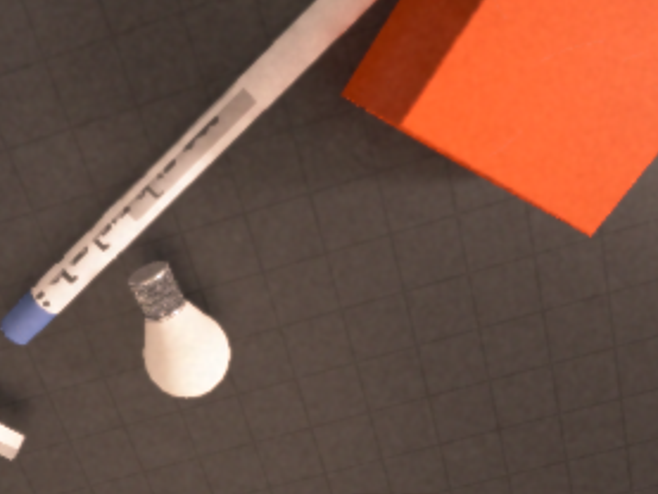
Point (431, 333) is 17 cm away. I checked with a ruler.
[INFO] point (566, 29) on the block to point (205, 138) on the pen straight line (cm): 7
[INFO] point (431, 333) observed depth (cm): 17
